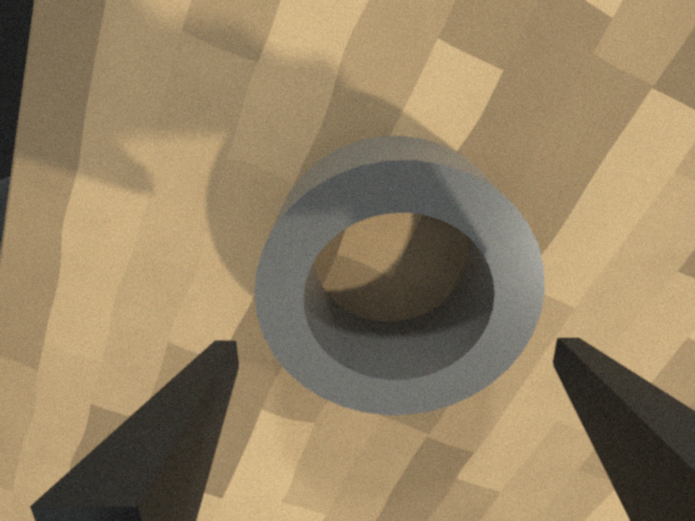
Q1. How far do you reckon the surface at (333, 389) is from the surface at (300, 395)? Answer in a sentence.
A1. Measured in 3D, the distance from the surface at (333, 389) to the surface at (300, 395) is 69 mm.

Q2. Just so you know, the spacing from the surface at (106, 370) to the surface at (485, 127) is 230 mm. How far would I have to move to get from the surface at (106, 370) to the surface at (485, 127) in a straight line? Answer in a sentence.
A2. As the crow flies, the surface at (106, 370) to the surface at (485, 127) is 230 mm.

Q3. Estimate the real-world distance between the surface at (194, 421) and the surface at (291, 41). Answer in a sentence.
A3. In the real scene, the surface at (194, 421) and the surface at (291, 41) are separated by 150 mm, point to point.

